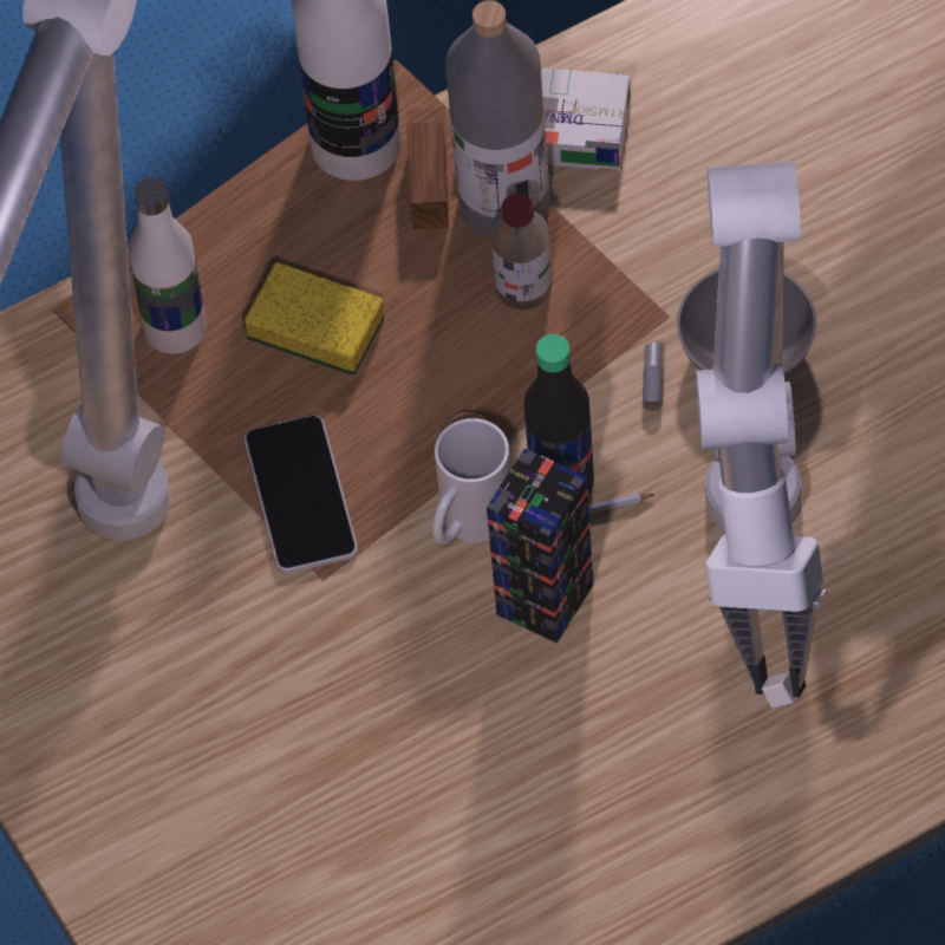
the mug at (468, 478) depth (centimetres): 514
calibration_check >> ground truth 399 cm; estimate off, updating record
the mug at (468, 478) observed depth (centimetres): 399
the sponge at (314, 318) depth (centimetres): 404
